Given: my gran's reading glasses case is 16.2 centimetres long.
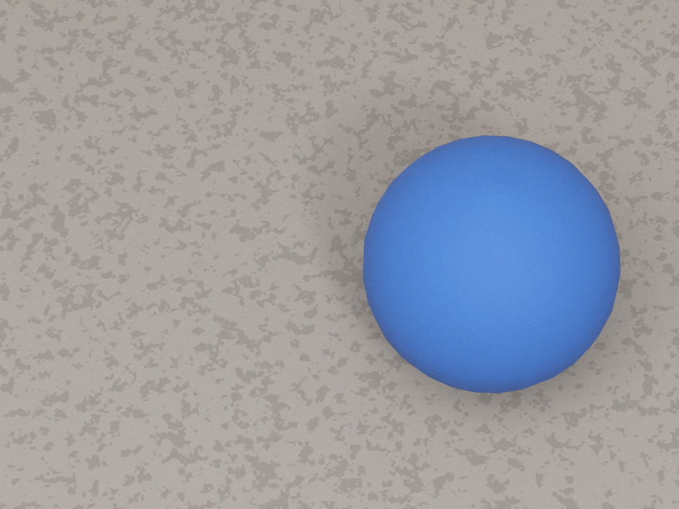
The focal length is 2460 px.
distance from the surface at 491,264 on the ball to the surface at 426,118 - 9.4 centimetres
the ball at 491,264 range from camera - 51.5 centimetres
